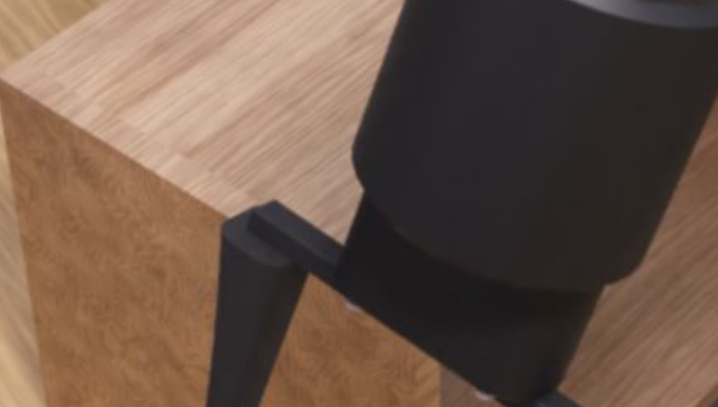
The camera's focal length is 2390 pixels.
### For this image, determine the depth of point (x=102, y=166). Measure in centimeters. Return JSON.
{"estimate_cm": 93}

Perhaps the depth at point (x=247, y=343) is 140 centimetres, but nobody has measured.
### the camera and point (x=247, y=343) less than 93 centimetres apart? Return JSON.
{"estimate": true}

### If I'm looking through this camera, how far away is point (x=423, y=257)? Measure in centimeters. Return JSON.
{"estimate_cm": 49}

